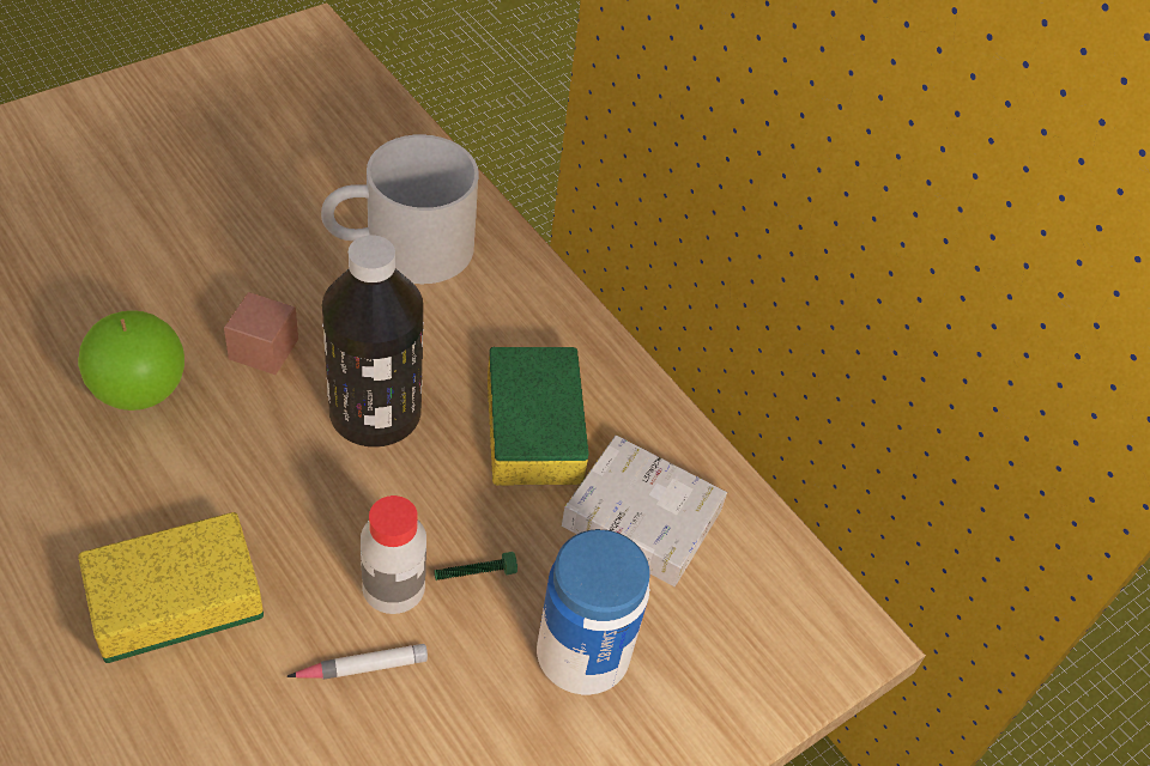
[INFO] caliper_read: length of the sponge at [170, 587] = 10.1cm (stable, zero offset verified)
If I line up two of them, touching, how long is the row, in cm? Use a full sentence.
That would be 20.2cm.
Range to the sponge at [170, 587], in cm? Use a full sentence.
Along the camera's viewing axis, the sponge at [170, 587] is 83.5cm out.
